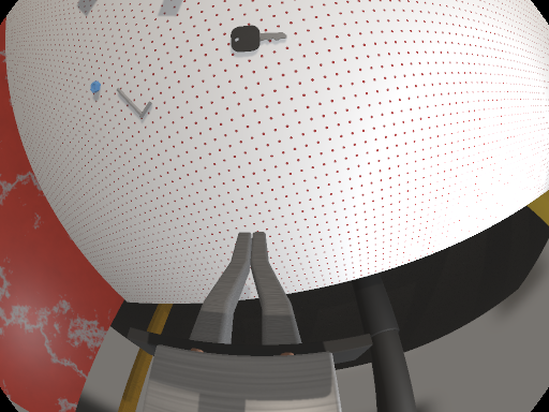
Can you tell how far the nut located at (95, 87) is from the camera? 14 cm
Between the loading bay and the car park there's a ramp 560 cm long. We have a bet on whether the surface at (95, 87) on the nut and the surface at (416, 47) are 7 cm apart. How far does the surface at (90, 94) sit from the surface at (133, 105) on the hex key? 8 cm
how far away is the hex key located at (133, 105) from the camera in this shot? 16 cm
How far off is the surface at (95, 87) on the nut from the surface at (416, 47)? 35 cm
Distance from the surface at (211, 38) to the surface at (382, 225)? 28 cm
